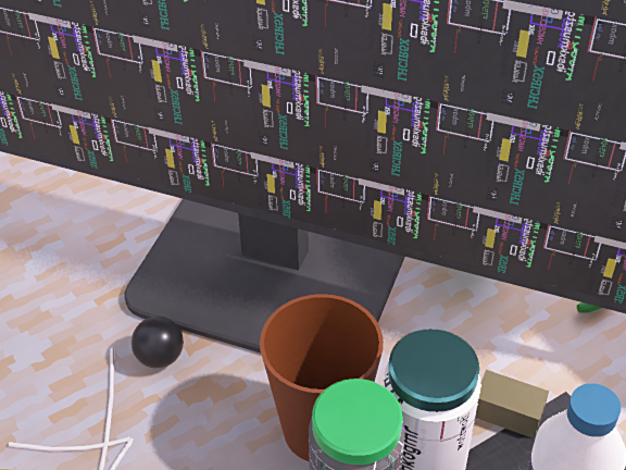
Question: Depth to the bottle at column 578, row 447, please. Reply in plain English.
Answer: Around 627 millimeters.

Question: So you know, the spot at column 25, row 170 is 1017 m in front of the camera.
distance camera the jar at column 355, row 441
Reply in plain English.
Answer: Maybe 643 millimeters.

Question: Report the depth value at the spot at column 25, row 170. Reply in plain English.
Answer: 1017 m can't be right. It looks like about 1017 millimeters.

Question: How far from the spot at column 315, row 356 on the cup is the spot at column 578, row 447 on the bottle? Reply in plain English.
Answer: My estimate is 233 millimeters.

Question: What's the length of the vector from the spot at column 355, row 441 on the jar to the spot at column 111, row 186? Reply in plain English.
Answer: About 457 millimeters, straight-line.

